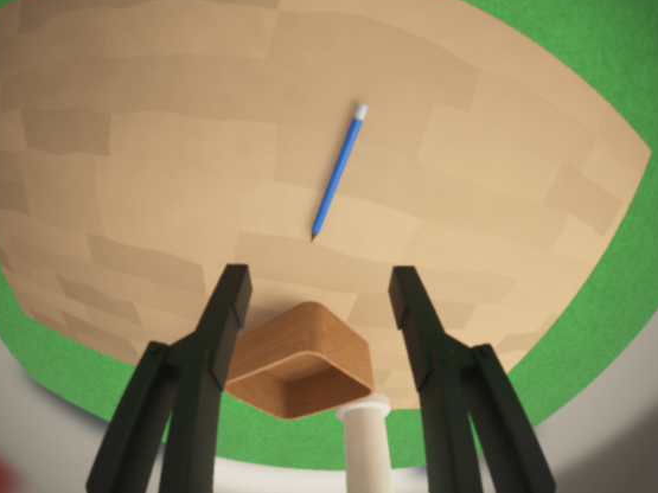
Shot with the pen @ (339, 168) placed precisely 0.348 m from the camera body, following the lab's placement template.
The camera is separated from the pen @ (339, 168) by 0.348 m.
